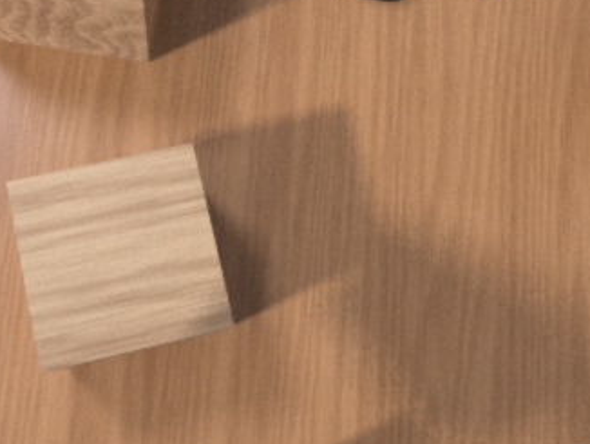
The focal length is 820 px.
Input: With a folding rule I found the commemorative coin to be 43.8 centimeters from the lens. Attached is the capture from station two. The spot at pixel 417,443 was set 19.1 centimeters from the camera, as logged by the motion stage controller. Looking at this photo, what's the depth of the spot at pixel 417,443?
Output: 19.1 centimeters
